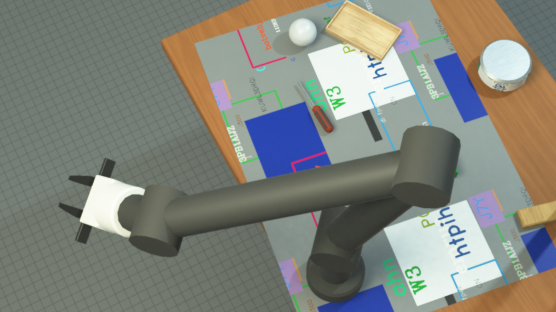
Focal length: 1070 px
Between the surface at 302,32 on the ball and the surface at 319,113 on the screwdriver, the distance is 14 centimetres.
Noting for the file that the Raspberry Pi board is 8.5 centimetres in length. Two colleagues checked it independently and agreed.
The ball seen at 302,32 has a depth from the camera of 178 centimetres.
